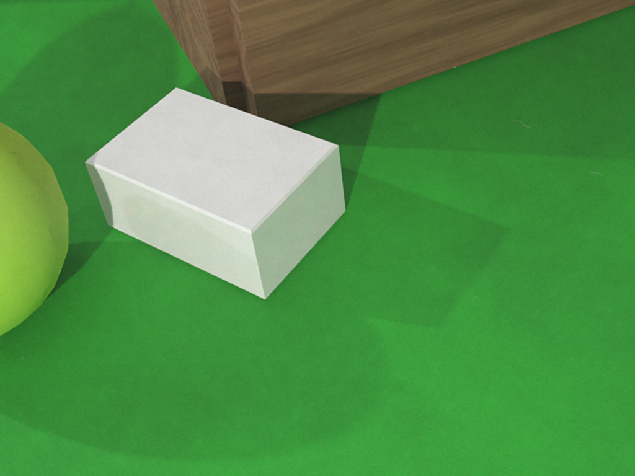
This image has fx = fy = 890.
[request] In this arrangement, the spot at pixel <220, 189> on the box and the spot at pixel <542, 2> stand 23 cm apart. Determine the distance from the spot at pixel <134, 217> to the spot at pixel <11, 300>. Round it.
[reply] It comes to 8 cm.
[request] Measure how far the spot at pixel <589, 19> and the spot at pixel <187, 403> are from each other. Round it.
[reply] It comes to 33 cm.
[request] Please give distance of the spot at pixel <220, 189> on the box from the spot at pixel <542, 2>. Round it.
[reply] Straight line: 23 cm.
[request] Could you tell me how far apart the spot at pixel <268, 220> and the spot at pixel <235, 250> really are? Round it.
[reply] It comes to 2 cm.
